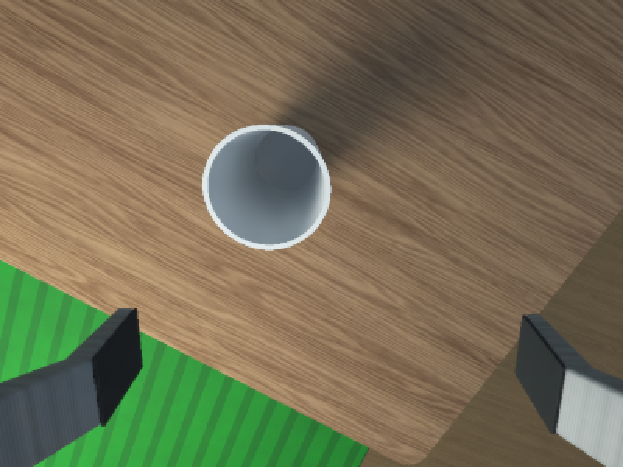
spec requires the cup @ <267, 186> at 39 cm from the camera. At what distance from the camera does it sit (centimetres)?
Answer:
38.3
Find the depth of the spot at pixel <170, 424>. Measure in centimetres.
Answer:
47.4
